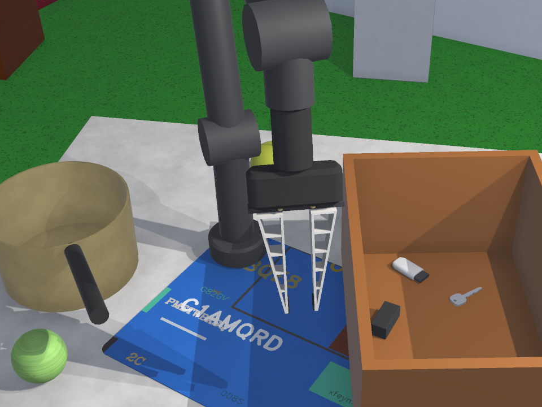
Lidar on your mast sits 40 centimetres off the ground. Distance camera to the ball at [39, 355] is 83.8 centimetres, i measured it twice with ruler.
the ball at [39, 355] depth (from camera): 83.8 centimetres
